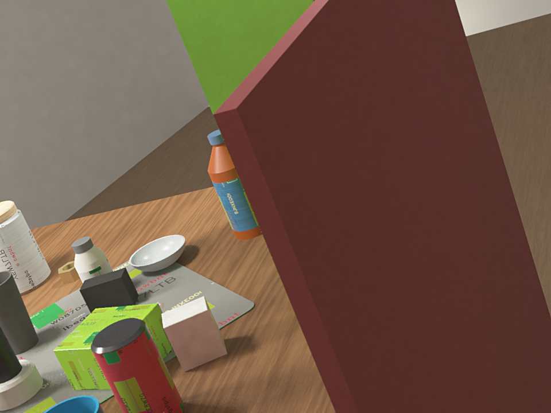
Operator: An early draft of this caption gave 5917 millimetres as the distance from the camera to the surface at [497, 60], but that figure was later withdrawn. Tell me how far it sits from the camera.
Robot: roughly 4977 millimetres
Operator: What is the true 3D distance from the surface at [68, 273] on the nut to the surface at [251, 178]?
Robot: roughly 938 millimetres
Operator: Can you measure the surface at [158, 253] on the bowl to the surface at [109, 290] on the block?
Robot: roughly 160 millimetres
